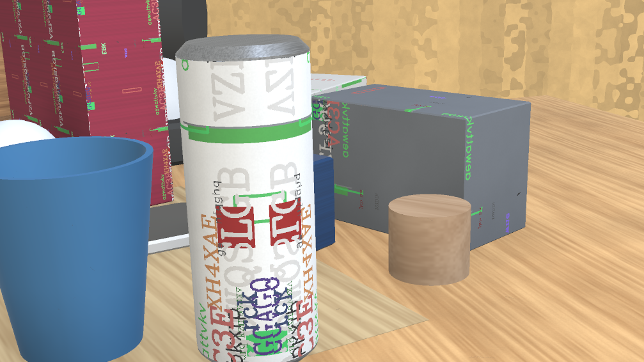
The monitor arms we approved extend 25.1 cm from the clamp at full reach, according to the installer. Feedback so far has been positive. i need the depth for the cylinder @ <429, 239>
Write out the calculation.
Actual size ≈ 4.1 cm
Edge pixels: (389, 239), (469, 239)
Size in the image = 469 - 389 = 80 px
Focal length ≈ 860 px
Distance = focal length × actual size / size in the image = 860 × 4.1 / 80 = 44.1 cm
